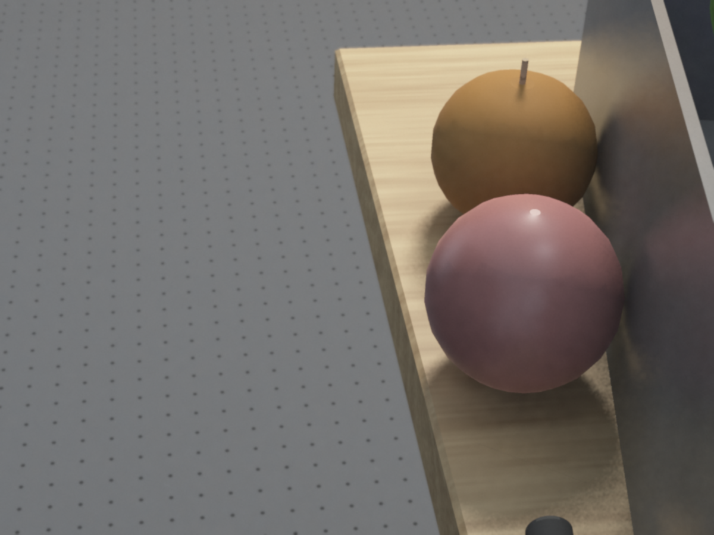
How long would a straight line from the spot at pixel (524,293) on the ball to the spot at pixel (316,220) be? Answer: ~1315 millimeters
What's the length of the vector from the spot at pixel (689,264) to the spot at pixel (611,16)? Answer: ~179 millimeters
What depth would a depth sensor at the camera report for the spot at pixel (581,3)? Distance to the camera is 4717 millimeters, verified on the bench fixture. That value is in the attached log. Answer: 4717 millimeters
